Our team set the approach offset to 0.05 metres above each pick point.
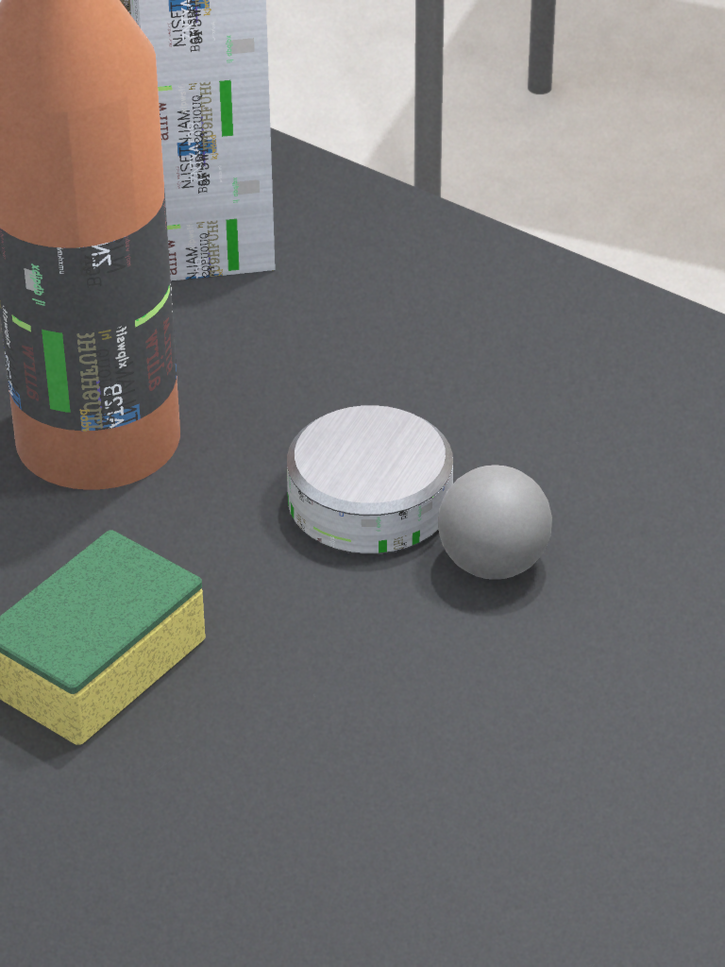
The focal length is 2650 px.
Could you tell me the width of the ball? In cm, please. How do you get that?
Distance from the camera ≈ 130.8 cm
Endpoints: (444, 547), (545, 496)
Size in pixels = √((545 - 444)² + (547 - 496)²) = 113 px
Real size = distance from the camera × size in pixels / focal length = 130.8 × 113 / 2650 = 5.6 cm
